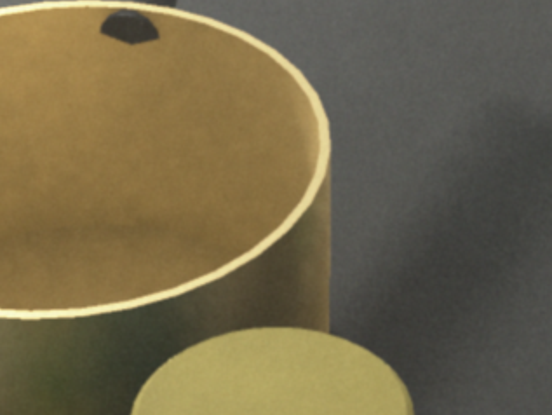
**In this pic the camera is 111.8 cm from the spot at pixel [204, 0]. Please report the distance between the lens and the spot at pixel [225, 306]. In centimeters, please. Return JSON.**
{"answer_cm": 83.8}

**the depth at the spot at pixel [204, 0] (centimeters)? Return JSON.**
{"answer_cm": 111.8}

